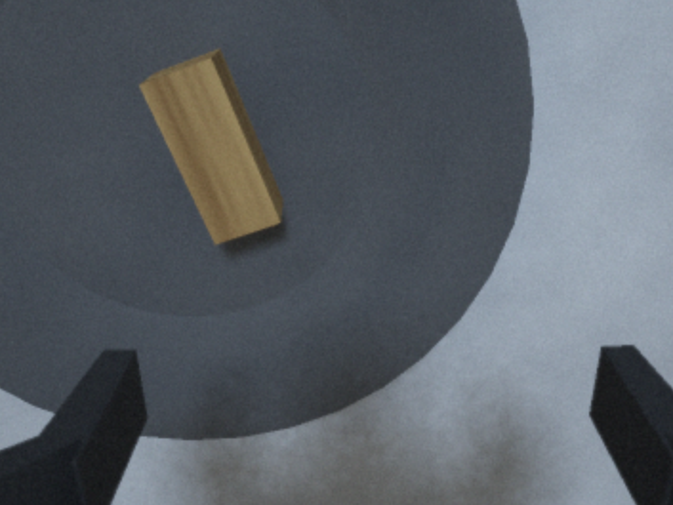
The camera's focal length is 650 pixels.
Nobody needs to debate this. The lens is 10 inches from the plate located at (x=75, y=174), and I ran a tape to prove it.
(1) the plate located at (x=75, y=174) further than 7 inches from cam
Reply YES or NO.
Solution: YES
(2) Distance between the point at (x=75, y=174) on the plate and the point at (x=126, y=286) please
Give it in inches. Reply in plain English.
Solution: Straight-line distance, the point at (x=75, y=174) on the plate to the point at (x=126, y=286): 2 inches.
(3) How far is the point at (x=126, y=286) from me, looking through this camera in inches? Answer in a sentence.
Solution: The distance between the lens and the point at (x=126, y=286) is 10.9 inches.
